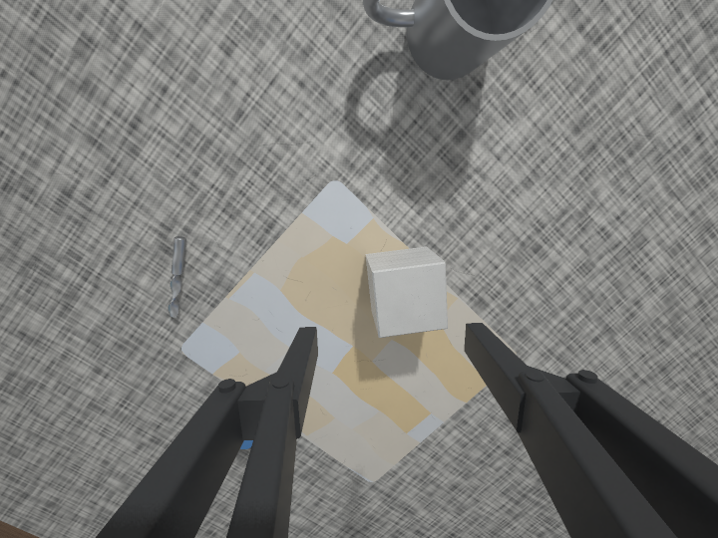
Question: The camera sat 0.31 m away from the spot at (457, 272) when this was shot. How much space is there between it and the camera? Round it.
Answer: 0.31 m.

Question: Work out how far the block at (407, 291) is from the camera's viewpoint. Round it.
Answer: Approximately 0.25 m.

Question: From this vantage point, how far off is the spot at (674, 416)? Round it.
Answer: Approximately 0.38 m.

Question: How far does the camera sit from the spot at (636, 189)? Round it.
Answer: Approximately 0.3 m.

